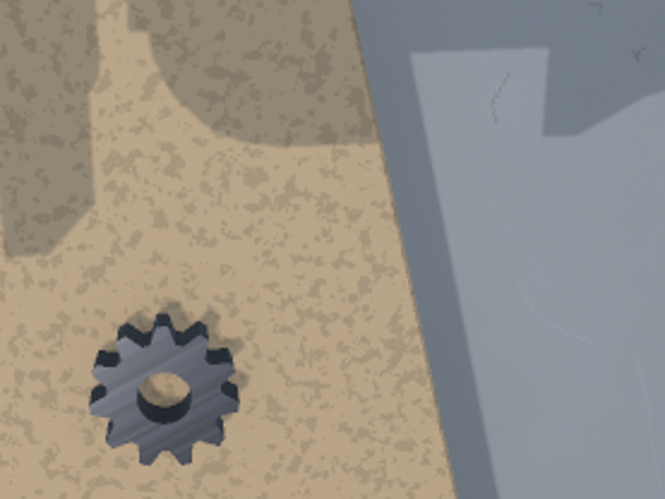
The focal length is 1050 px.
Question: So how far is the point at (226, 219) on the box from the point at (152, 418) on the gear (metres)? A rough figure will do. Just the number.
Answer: 0.04

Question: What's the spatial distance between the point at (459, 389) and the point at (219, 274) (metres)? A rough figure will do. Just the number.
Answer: 0.09

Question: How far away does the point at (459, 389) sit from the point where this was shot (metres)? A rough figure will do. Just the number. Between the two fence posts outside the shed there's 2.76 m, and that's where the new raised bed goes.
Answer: 0.27

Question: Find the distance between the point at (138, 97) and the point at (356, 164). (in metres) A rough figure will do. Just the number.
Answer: 0.04

